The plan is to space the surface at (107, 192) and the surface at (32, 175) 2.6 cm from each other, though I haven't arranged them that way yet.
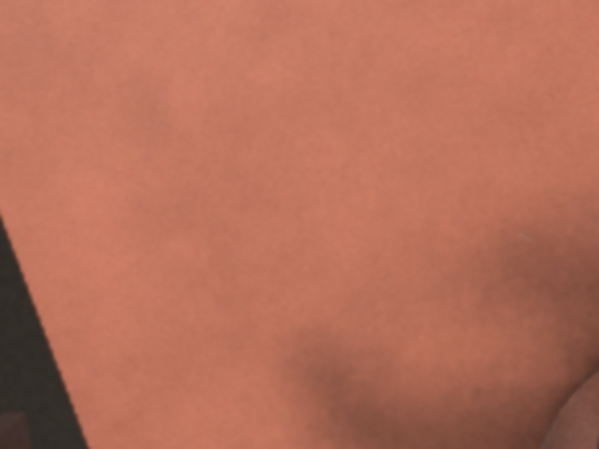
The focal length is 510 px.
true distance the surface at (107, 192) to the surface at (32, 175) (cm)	2.7
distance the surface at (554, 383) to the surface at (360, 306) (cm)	8.6
